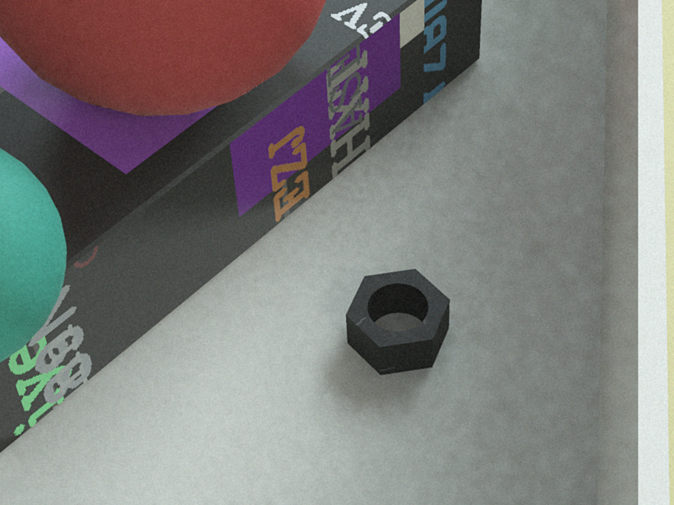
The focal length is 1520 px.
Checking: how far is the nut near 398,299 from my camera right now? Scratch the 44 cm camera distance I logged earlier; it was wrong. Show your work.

Actual size ≈ 2.2 cm
Endpoints: (346, 329), (449, 314)
Apparent size = √((449 − 346)² + (329 − 314)²) = 104 px
Depth = focal length × actual size / apparent size = 1520 × 2.2 / 104 = 32.2 cm
